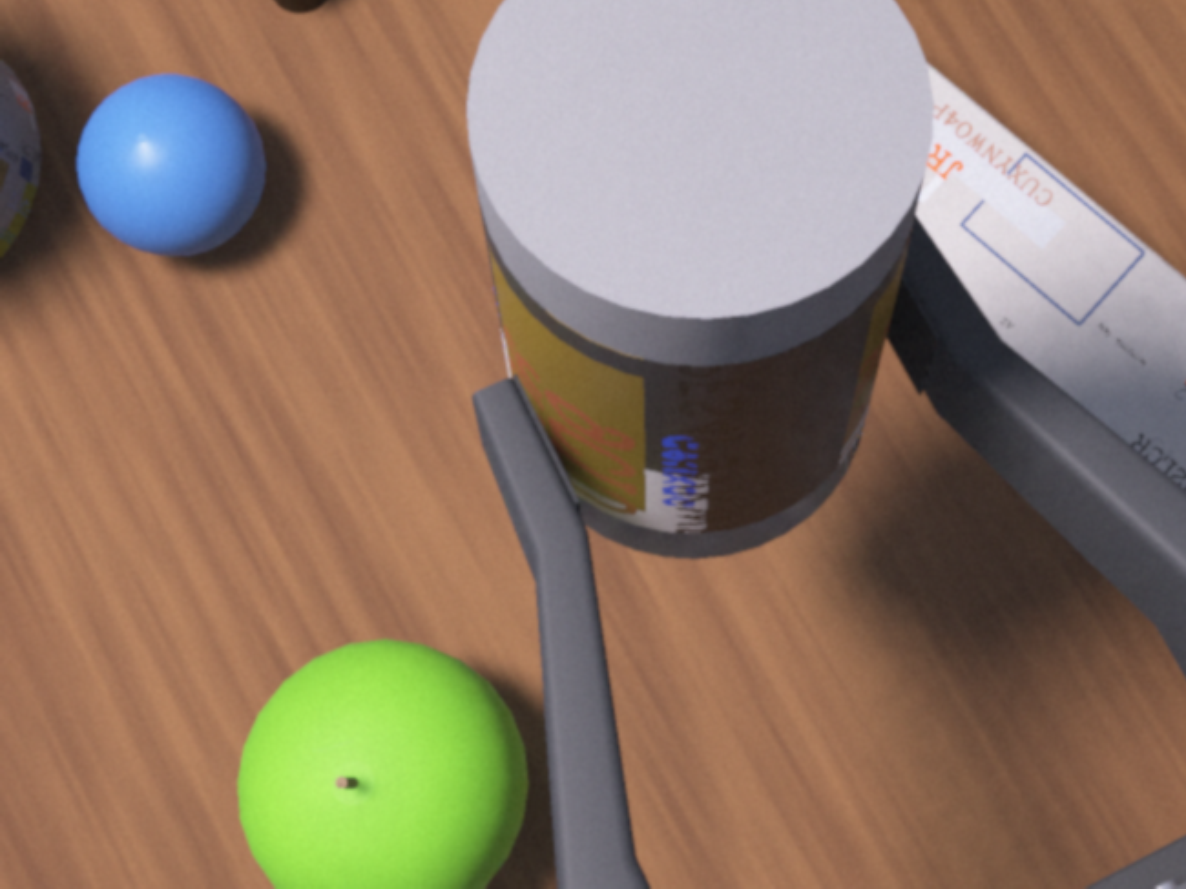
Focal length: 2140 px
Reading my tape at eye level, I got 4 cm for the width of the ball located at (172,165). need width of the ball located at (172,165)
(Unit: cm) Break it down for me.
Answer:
Actual span = 4.0 cm (given)
So the width is 4.0 cm.
